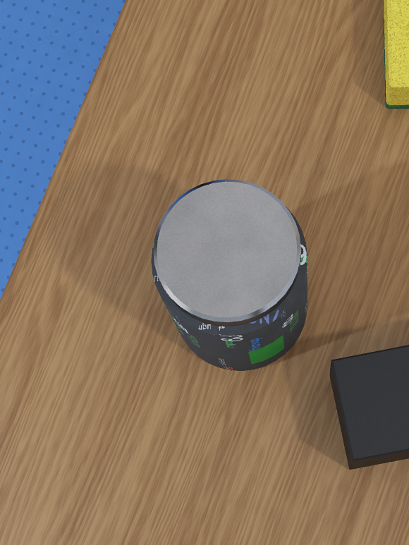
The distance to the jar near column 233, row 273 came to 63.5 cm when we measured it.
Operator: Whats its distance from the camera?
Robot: 63.5 cm
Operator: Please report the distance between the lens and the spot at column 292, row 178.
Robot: 79.1 cm
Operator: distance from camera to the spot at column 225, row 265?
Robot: 63.6 cm
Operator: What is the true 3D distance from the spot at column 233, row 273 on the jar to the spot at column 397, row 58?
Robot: 20.8 cm
